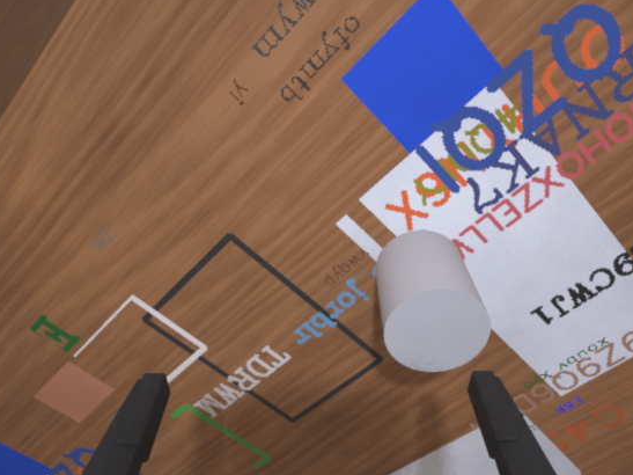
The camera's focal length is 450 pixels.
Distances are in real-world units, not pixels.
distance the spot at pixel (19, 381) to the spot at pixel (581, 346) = 0.22 m.
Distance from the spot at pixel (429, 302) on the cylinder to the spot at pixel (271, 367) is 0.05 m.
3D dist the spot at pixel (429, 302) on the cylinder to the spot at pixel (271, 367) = 0.05 m.
